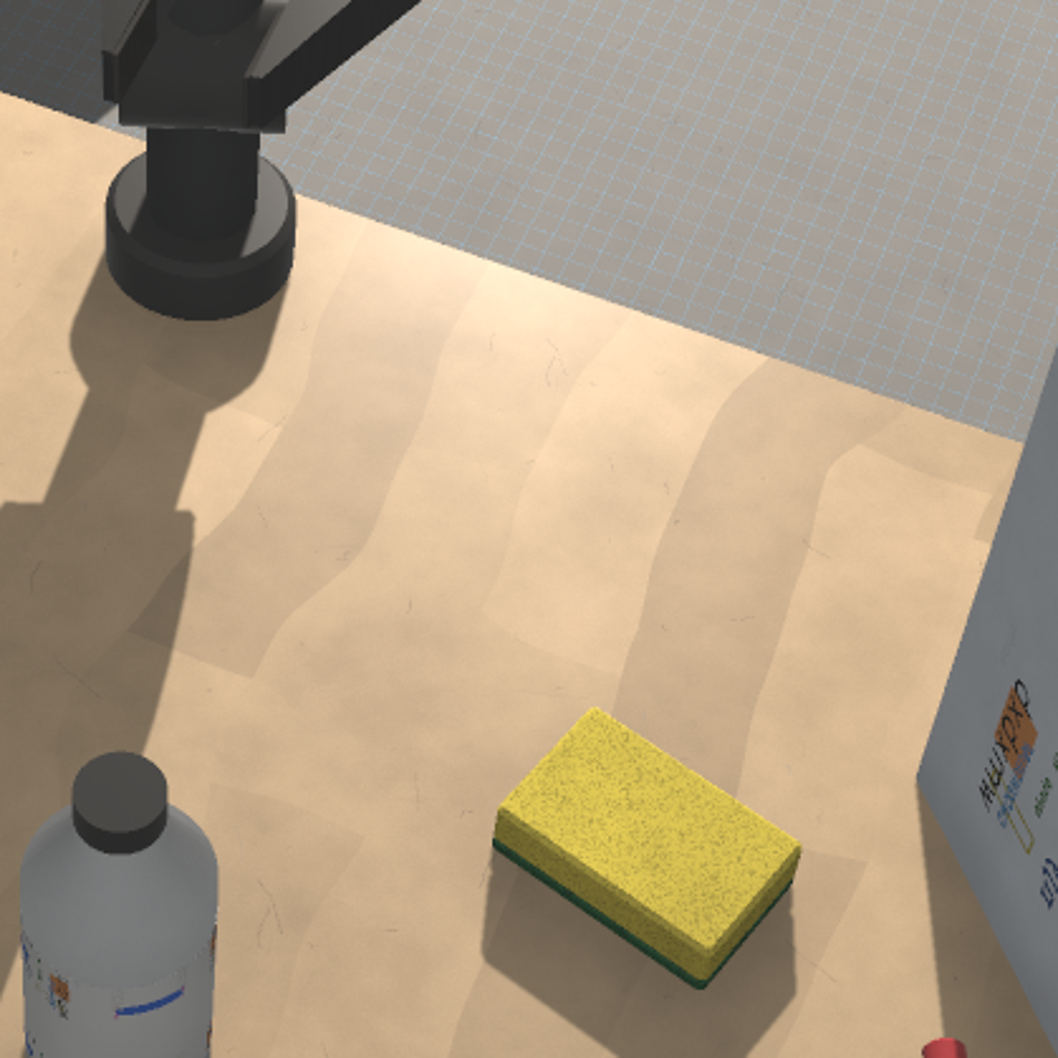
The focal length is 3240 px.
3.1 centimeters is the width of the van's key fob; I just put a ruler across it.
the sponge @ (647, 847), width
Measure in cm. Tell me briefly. For the sponge @ (647, 847), the width is 6.6 centimeters.
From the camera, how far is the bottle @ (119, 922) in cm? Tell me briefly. The range from the camera to the bottle @ (119, 922) is 102.3 centimeters.
